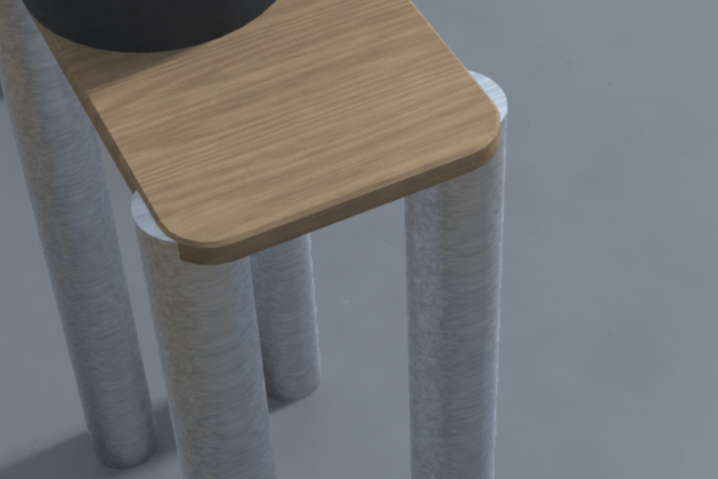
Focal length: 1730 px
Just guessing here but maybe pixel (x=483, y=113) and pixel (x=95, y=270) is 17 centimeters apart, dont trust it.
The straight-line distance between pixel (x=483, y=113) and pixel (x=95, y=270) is 21.7 centimeters.
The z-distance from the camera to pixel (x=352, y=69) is 44.2 centimeters.
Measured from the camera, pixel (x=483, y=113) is 42.9 centimeters away.
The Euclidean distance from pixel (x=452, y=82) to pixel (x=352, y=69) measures 2.6 centimeters.
